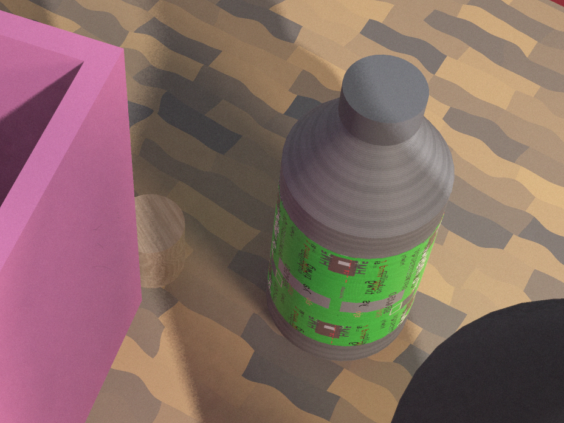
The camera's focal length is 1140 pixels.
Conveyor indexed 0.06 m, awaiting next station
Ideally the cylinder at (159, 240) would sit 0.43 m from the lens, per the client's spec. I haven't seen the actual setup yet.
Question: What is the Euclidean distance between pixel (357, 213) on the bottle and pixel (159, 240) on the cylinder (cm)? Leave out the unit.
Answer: 11.4

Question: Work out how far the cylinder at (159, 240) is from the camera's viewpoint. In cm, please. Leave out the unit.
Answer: 48.9

